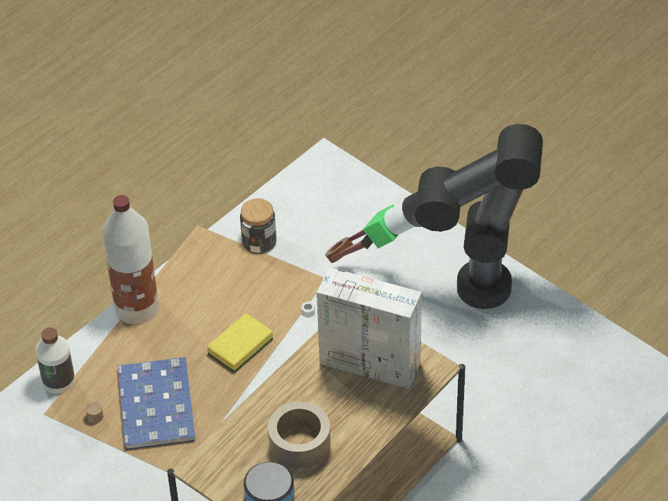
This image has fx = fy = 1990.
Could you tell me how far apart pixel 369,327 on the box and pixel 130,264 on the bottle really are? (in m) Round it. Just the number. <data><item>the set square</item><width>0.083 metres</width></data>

0.6

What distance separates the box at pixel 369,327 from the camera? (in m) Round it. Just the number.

3.4

